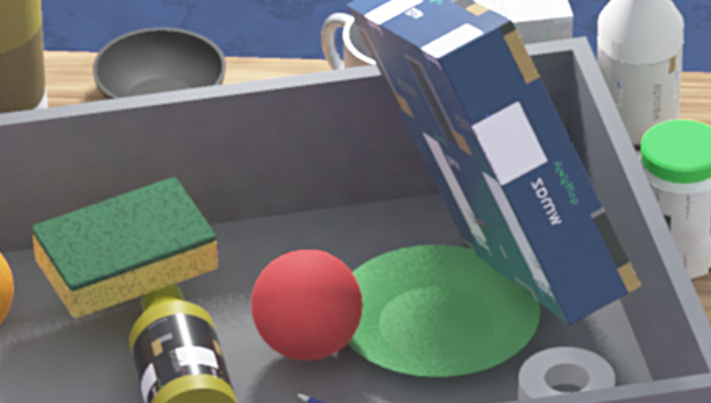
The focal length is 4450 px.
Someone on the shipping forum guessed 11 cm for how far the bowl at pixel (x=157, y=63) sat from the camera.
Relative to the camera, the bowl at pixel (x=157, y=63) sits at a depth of 344 cm.
